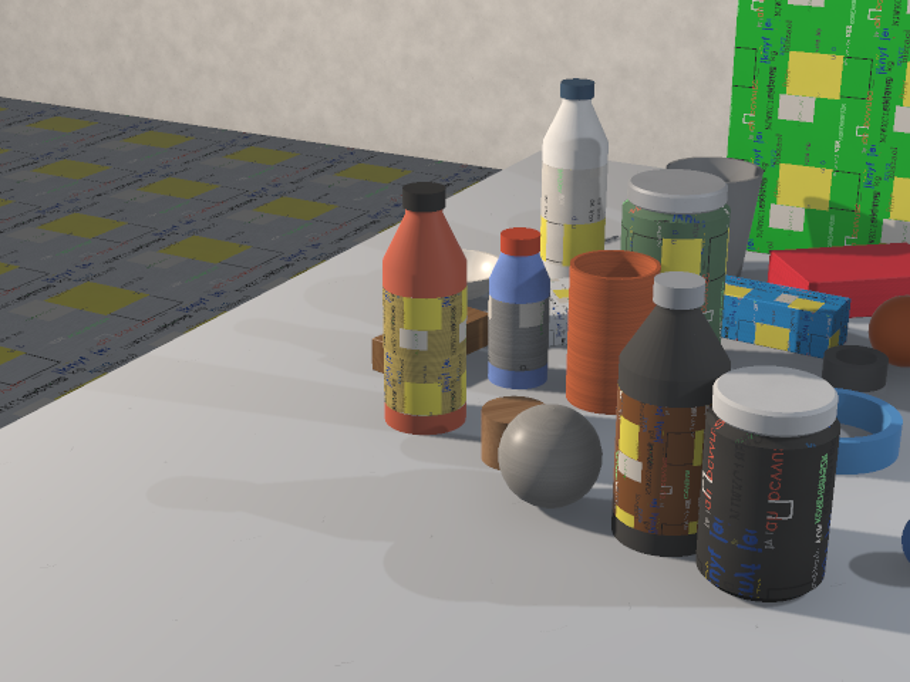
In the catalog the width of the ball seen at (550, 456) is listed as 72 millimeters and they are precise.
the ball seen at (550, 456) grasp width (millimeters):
72
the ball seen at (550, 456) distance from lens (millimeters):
1054
